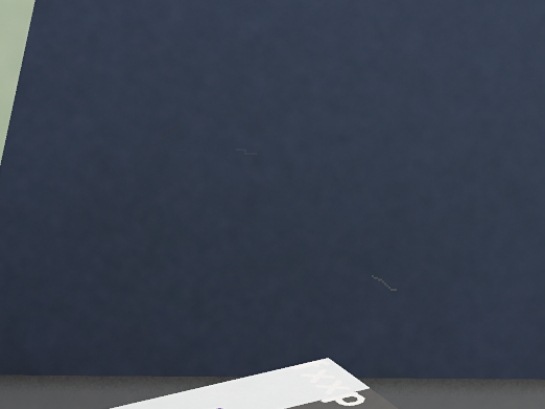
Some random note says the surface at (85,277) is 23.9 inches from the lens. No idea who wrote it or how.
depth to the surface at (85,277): 20.9 inches
